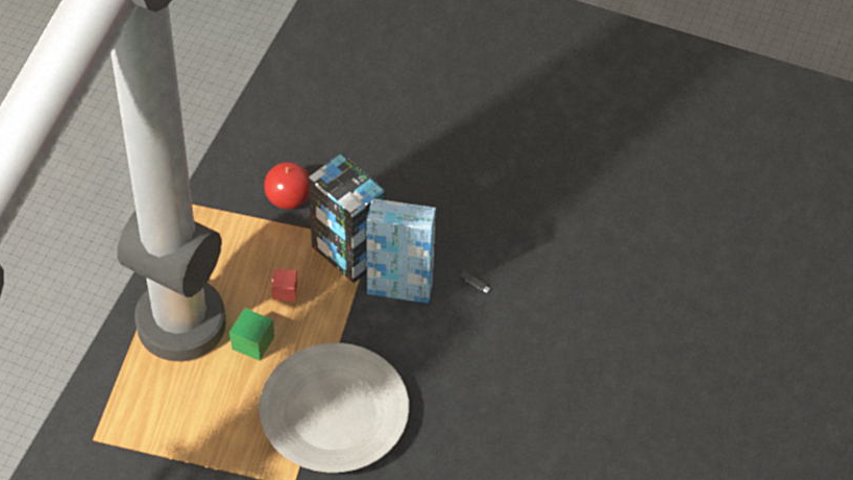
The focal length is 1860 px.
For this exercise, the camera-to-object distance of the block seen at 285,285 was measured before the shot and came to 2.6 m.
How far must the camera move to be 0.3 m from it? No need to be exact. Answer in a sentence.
Going by the figure you gave, it's 2.3 m.
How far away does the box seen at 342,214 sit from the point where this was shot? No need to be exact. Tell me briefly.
Depth: 2.5 m.
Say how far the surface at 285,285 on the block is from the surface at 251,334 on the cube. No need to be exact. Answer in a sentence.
I get 0.1 m.
